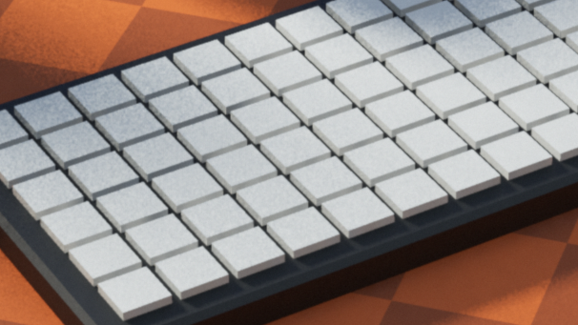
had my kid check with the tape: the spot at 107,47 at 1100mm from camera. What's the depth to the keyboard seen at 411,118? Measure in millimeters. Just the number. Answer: 1035
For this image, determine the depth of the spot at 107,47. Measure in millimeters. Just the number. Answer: 1100
